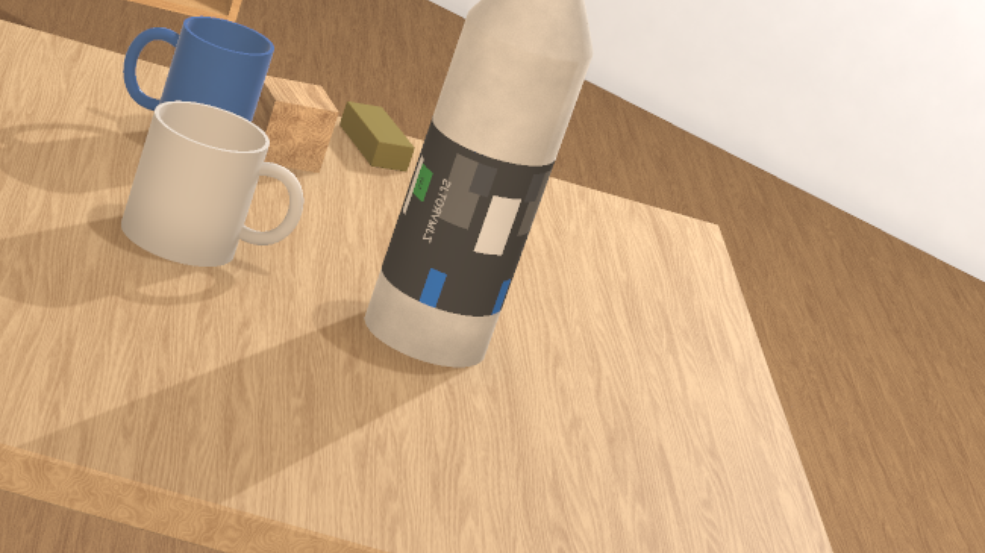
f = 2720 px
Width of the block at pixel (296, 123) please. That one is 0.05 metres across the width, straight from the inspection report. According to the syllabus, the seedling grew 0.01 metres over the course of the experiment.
You said it's 0.05 metres.

